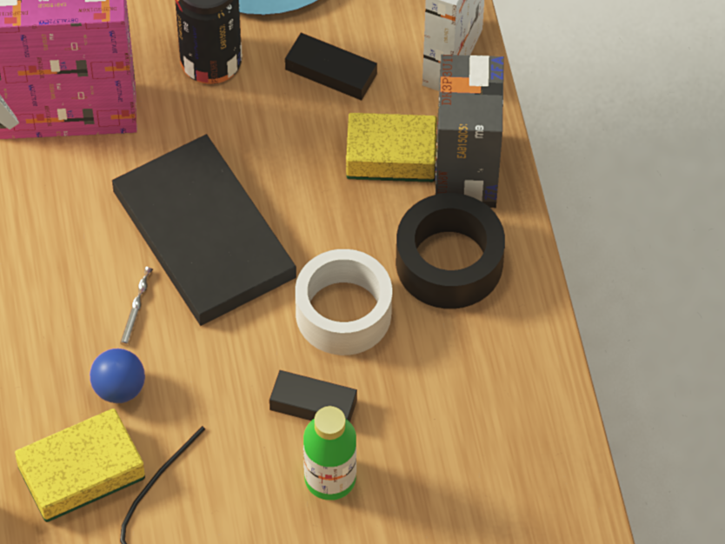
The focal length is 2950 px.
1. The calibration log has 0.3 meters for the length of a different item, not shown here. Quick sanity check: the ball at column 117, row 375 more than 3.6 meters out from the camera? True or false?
false
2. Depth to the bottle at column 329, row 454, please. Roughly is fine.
about 2.9 meters
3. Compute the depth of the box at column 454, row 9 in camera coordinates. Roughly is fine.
about 3.1 meters
